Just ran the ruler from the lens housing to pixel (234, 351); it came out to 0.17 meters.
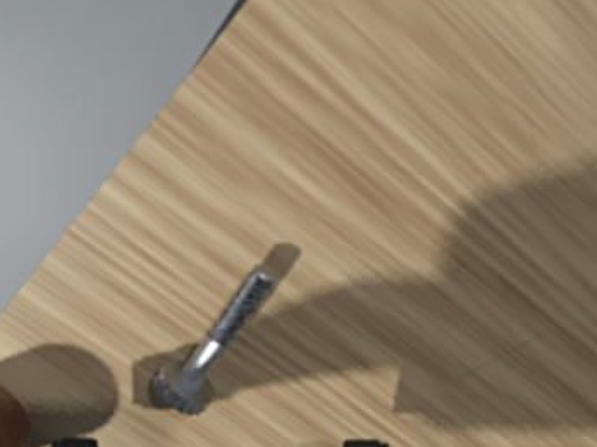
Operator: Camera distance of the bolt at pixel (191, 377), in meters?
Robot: 0.16 meters
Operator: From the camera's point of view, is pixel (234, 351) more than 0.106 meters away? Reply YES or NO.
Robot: YES
